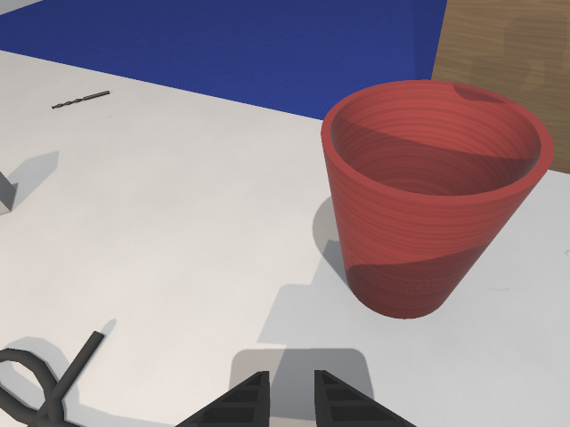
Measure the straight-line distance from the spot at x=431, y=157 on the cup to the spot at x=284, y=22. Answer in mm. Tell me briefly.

About 2852 millimetres, straight-line.

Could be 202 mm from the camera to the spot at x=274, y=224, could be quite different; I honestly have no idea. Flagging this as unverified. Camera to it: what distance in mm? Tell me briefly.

Its depth is about 194 millimetres.

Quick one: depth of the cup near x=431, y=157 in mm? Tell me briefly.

Looks like 146 millimetres.

